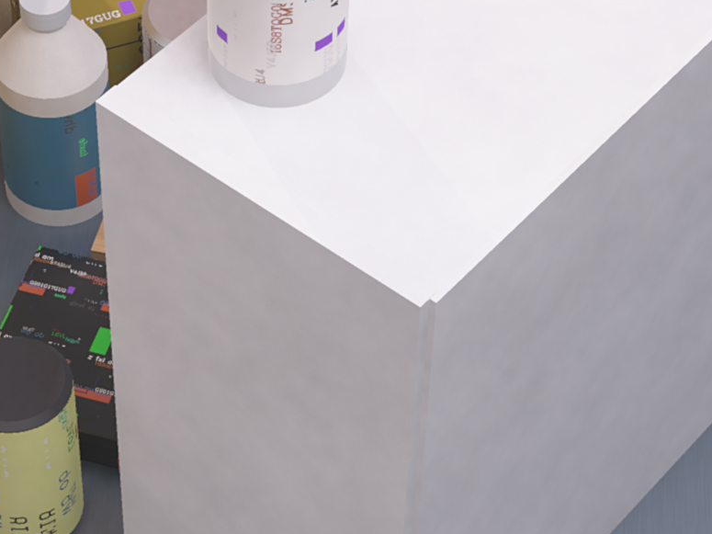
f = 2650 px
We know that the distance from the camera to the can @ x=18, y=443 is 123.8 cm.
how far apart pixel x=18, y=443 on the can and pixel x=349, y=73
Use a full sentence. Pixel x=18, y=443 on the can and pixel x=349, y=73 are 28.5 cm apart.
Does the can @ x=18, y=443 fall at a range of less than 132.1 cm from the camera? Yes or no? Yes.
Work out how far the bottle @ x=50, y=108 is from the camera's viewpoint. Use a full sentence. The scene depth at the bottle @ x=50, y=108 is 138.1 cm.
